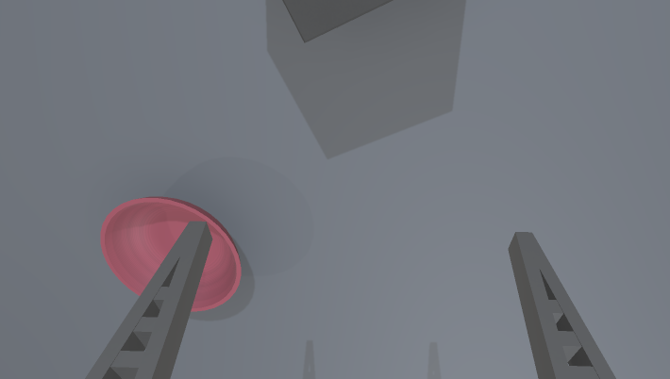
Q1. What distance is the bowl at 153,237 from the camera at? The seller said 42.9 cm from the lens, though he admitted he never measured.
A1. 32.4 cm

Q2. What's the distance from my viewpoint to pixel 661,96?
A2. 22.5 cm

